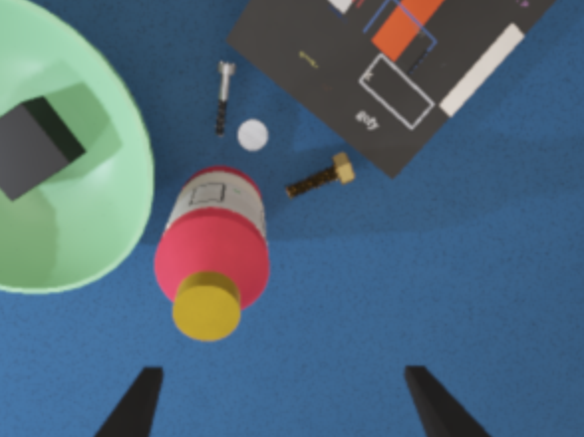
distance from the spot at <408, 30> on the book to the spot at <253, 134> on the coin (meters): 0.11
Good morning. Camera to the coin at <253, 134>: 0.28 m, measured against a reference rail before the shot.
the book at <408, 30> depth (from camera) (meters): 0.25
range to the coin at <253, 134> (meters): 0.28
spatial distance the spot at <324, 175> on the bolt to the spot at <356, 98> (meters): 0.05
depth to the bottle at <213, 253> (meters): 0.19
